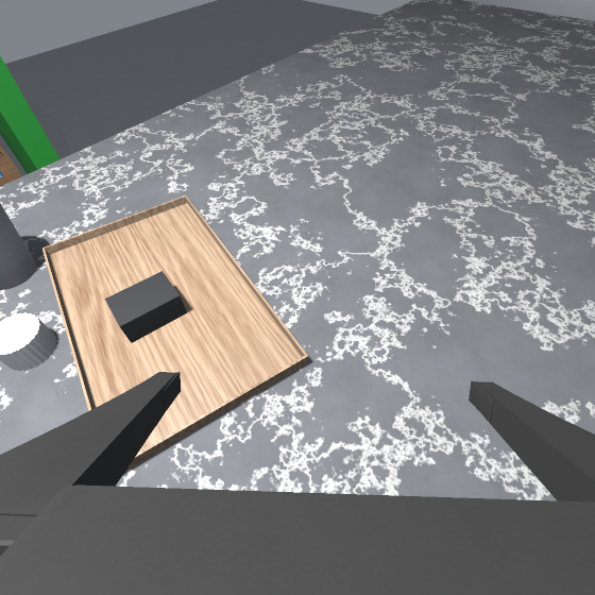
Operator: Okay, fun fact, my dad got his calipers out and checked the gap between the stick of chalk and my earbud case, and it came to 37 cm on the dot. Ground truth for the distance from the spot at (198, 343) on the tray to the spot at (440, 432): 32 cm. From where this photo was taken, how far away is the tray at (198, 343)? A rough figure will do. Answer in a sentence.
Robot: Measured from the camera, the tray at (198, 343) is 49 cm away.
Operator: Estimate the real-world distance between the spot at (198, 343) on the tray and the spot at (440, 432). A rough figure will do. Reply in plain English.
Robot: Straight-line distance, the spot at (198, 343) on the tray to the spot at (440, 432): 32 cm.
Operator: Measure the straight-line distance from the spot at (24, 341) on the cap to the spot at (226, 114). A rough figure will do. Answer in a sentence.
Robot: From the spot at (24, 341) on the cap to the spot at (226, 114) it is 72 cm.
